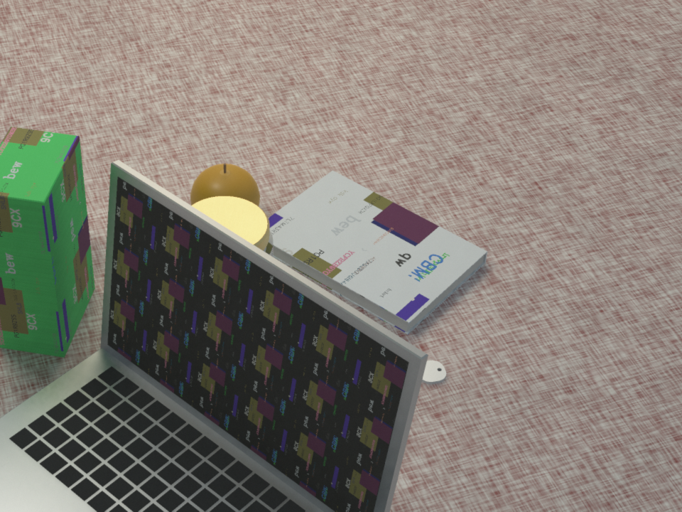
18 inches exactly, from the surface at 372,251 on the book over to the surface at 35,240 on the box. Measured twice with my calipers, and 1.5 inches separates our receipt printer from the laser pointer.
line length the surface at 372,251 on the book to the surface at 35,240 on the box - 18 inches
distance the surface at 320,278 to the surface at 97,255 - 11.5 inches
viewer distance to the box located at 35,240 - 54.8 inches
